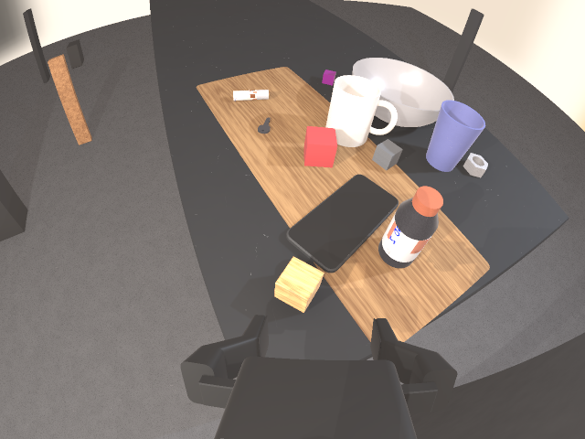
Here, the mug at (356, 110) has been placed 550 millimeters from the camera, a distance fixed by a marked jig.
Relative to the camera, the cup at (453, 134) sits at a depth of 525 millimeters.
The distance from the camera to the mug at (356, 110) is 550 millimeters.
